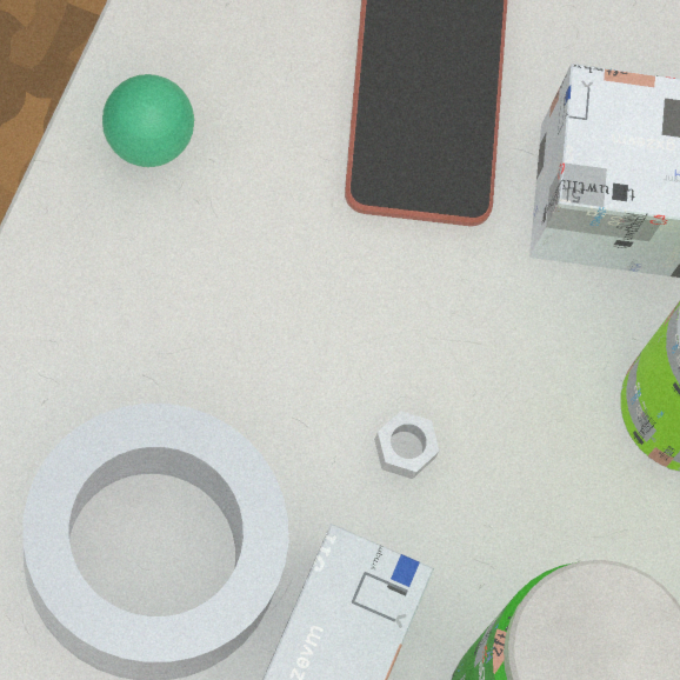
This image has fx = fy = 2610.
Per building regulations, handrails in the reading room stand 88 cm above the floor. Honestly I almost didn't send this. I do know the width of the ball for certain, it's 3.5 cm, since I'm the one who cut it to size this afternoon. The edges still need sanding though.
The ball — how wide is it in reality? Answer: Based on your figure, 3.5 cm.
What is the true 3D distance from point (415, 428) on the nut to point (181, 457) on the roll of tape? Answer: Straight line: 9.7 cm.
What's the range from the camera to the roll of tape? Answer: The camera is 97.6 cm from the roll of tape.
